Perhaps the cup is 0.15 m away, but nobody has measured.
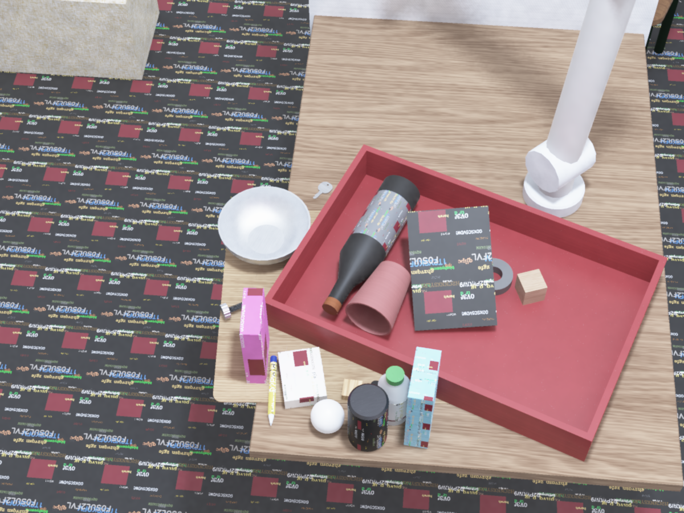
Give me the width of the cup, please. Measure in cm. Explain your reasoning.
Depth ≈ 199.6 cm
Edges: (363, 283), (398, 311)
Size in the image = sqrt((398 - 363)^2 + (311 - 283)^2) = 45 px
Focal length ≈ 1150 px
Actual size = depth * size in the image / focal length = 199.6 * 45 / 1150 = 7.8 cm
